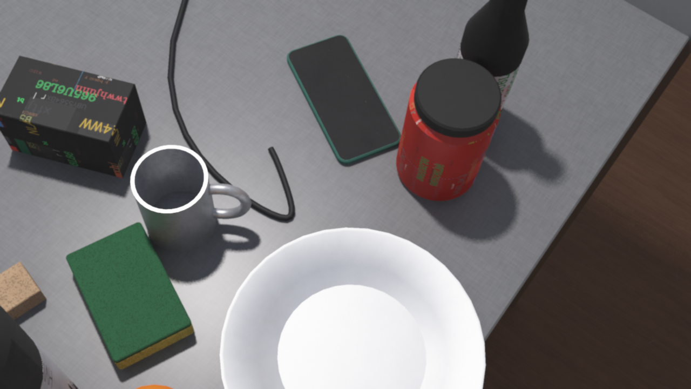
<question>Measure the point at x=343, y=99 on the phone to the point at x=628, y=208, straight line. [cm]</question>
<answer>120.4</answer>
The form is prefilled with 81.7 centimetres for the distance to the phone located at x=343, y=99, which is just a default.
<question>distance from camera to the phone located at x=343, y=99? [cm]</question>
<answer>89.6</answer>
